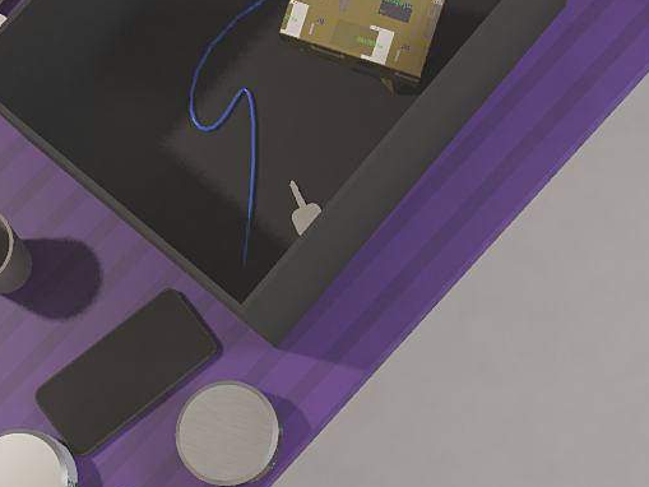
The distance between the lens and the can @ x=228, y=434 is 106.8 centimeters.
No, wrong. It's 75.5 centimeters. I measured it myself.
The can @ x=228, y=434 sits 75.5 centimeters from the camera.
